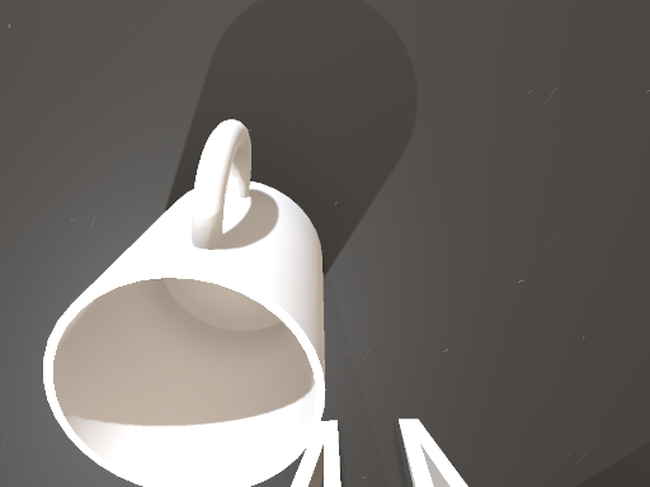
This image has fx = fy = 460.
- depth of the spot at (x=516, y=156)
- Approximately 9 inches
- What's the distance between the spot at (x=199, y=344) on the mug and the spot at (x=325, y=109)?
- Approximately 5 inches
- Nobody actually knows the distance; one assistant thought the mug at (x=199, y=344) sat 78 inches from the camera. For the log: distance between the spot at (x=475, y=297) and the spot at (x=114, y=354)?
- Approximately 7 inches
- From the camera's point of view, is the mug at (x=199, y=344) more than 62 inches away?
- No
